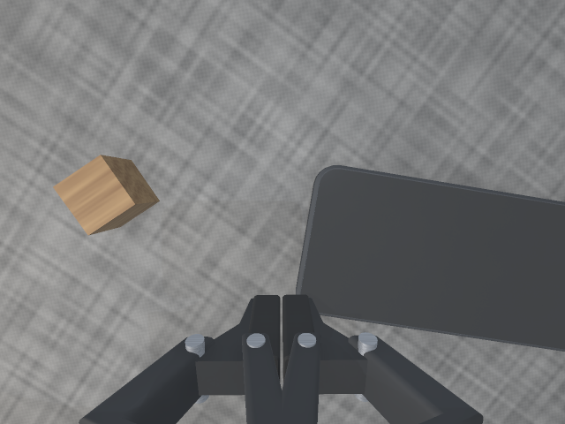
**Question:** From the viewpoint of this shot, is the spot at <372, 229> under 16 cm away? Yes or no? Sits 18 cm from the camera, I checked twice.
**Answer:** No

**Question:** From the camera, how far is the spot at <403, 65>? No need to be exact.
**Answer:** 18 cm

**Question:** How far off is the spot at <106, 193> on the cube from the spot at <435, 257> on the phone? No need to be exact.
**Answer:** 20 cm

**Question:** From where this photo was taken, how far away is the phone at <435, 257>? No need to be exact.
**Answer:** 18 cm

